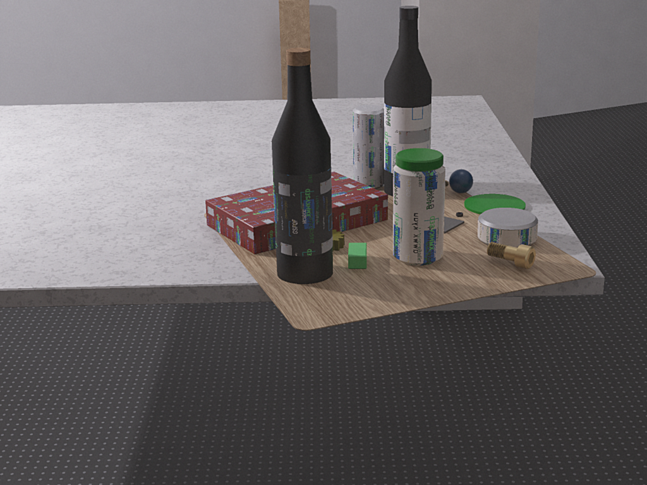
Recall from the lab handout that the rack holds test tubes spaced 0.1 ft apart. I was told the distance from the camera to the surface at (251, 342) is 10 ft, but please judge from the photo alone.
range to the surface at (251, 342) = 8.7 ft.
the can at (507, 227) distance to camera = 4.6 ft.
